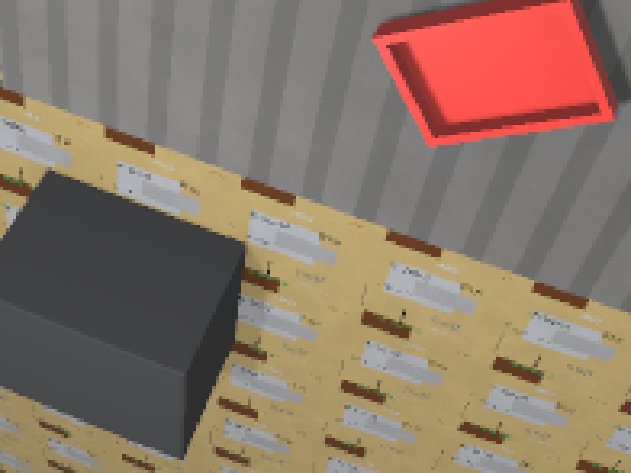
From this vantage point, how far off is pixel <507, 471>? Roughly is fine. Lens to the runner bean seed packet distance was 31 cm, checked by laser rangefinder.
I'd say 213 cm.
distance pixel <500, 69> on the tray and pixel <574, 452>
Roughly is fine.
Straight line: 167 cm.
